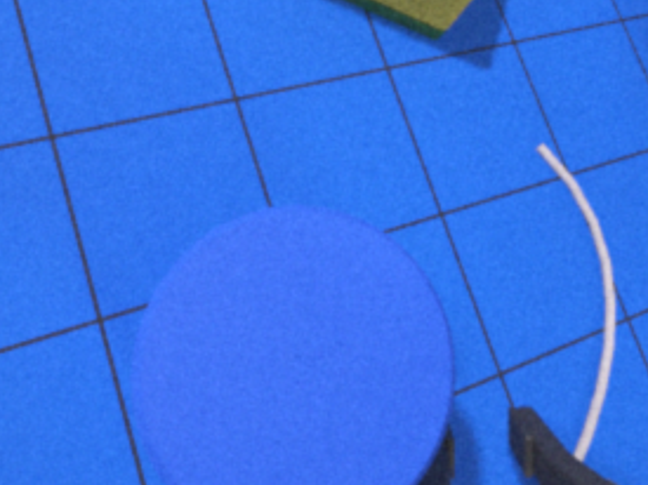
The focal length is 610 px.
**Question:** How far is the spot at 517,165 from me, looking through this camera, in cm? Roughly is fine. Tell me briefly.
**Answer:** 20 cm, roughly.

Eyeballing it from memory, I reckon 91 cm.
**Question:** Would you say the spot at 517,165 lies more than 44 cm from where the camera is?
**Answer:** no

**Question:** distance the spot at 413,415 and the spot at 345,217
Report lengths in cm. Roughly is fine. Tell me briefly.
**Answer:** roughly 3 cm

